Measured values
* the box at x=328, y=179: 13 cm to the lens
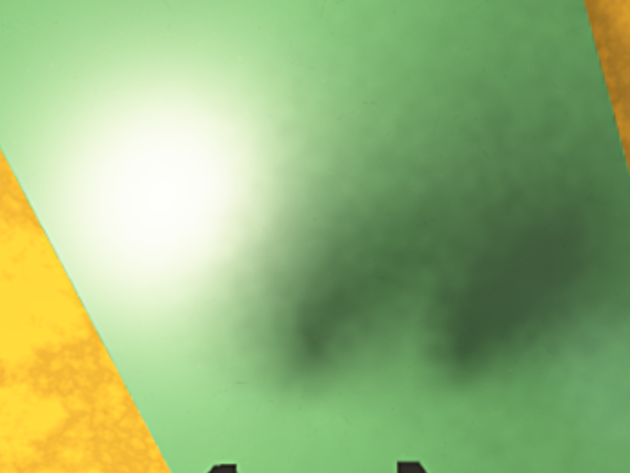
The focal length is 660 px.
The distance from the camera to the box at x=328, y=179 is 13 cm.
